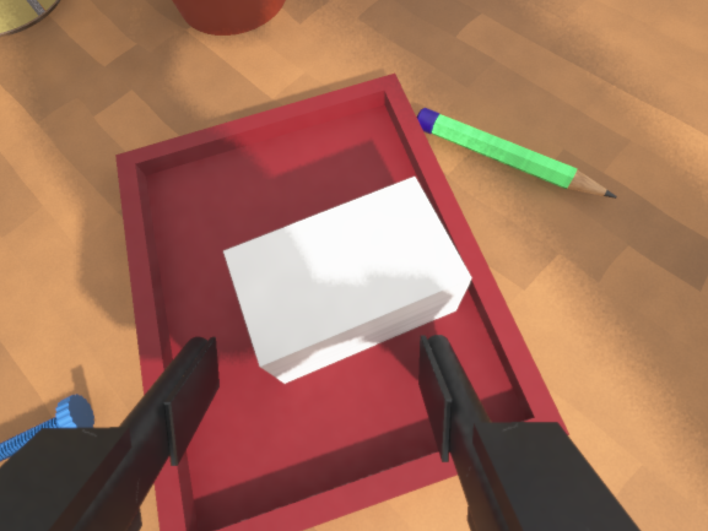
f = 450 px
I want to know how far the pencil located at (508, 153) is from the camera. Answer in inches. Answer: Approx. 7.4 in.
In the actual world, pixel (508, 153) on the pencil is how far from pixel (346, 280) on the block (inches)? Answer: Approx. 3.8 in.
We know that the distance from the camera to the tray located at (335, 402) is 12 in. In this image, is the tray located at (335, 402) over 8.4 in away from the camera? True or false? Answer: True.
